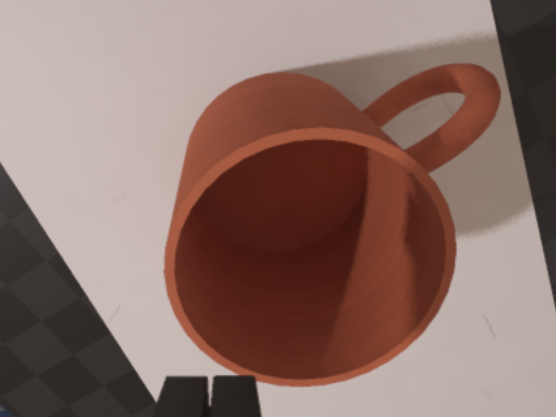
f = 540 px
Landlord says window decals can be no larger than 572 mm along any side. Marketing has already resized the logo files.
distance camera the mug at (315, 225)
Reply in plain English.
About 254 mm.

